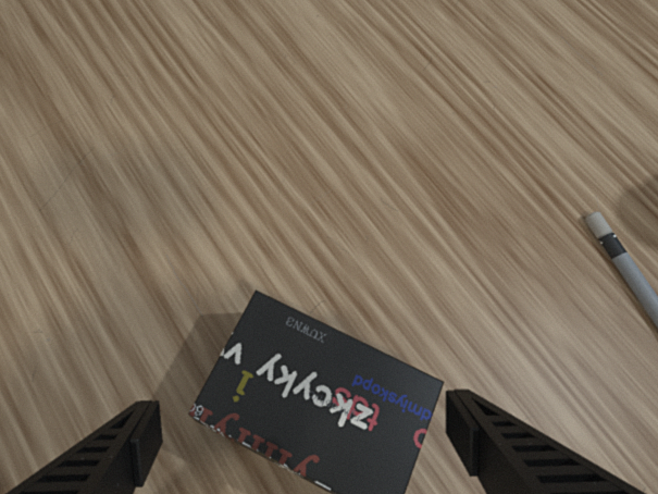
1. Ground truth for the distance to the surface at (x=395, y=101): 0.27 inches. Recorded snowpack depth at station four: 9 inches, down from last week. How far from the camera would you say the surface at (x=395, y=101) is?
It looks closer to 11.8 inches, so I'd double-check that 0.27 inches.
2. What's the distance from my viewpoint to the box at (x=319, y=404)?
7.7 inches
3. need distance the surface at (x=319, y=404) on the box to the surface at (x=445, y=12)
10.2 inches
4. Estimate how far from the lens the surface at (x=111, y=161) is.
10.2 inches
